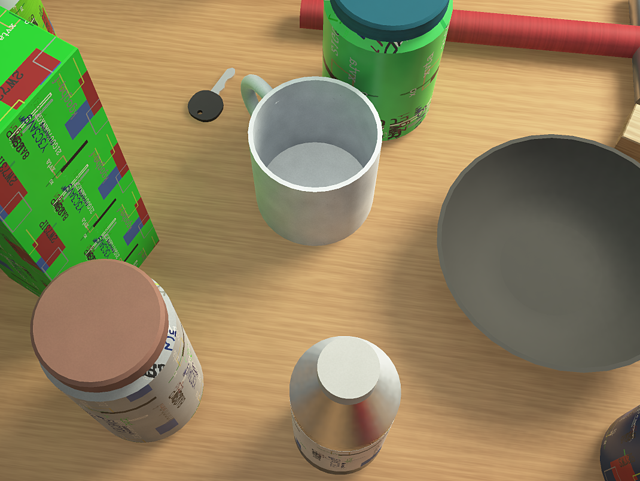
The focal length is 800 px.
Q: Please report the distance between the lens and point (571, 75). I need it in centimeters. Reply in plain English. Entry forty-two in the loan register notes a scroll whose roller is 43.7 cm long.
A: Approximately 62.7 cm.
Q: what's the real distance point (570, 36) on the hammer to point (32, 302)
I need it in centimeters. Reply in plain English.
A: ~44.1 cm
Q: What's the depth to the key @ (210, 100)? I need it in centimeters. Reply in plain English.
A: 61.1 cm, roughly.
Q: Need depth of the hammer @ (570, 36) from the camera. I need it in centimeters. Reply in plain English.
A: 61.4 cm or so.
